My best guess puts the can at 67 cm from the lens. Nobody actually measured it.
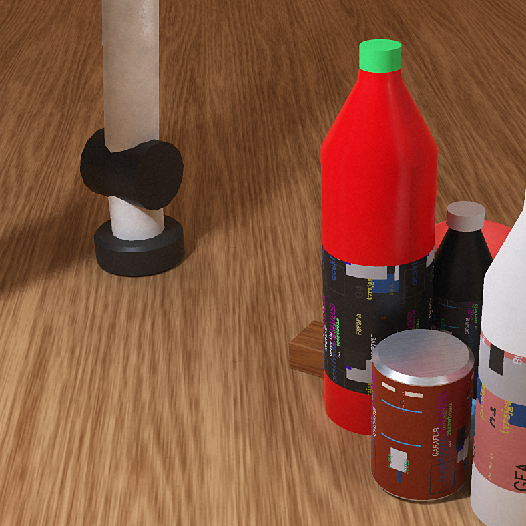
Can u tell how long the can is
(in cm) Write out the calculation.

Depth ≈ 79.2 cm
Edge pixels: (421, 501), (423, 329)
Size in the image = √((423 − 421)² + (501 − 329)²) = 172 px
Focal length ≈ 1070 px
True size = depth × size in the image / focal length = 79.2 × 172 / 1070 = 12.7 cm
